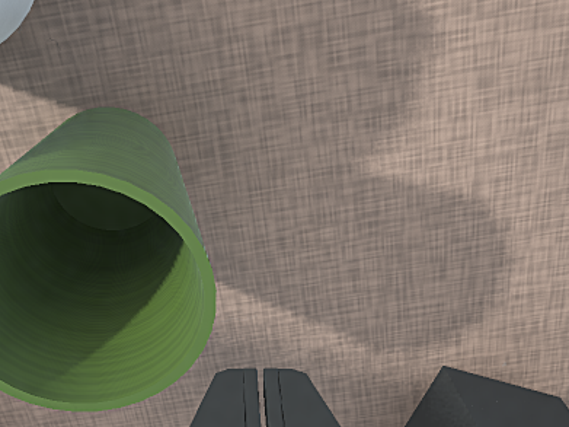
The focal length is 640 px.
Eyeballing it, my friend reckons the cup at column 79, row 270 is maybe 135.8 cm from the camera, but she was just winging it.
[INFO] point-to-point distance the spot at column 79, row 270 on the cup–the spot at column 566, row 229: 18.9 cm
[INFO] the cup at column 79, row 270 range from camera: 21.3 cm
